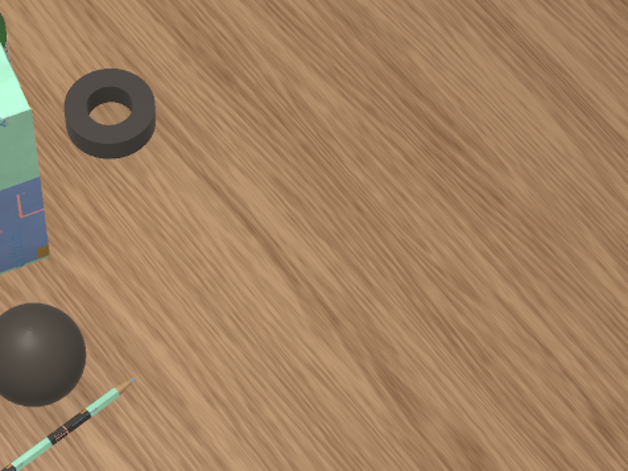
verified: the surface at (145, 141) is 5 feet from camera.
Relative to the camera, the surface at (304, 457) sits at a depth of 5 feet.
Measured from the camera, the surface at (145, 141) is 5 feet away.
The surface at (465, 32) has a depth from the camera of 5 feet.
